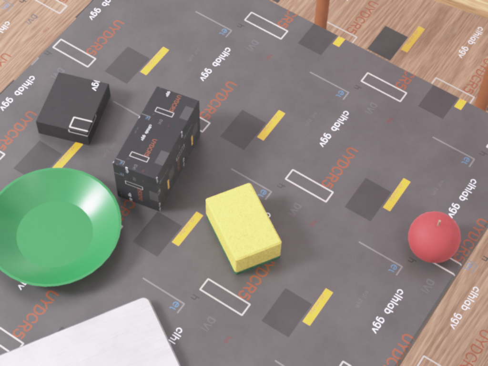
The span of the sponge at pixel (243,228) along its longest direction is 0.1 meters.
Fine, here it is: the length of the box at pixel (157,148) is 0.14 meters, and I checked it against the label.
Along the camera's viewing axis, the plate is 1.29 meters out.
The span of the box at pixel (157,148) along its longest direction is 0.14 meters.
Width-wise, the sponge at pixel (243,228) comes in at 0.06 meters.
